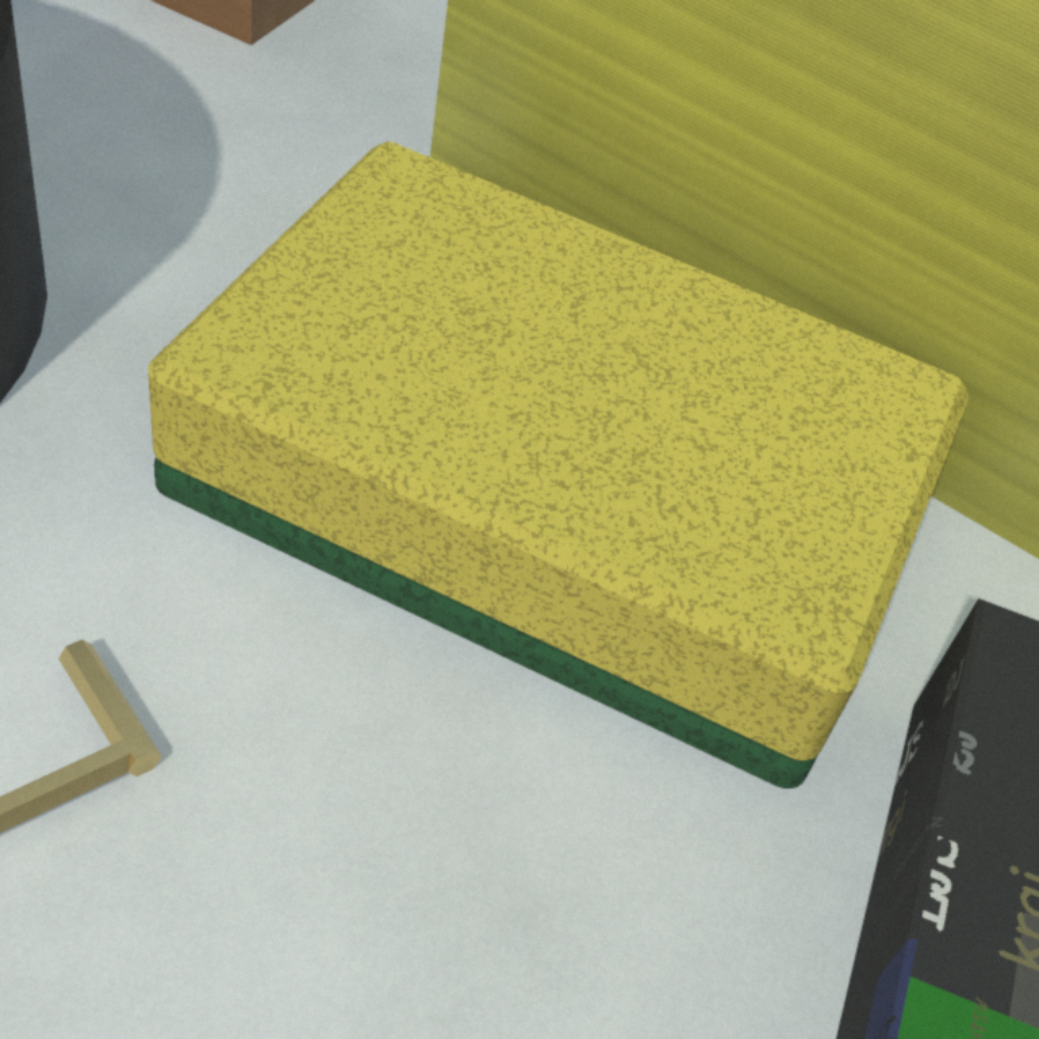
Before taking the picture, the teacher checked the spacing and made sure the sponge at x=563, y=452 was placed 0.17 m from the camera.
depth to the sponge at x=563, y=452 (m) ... 0.17
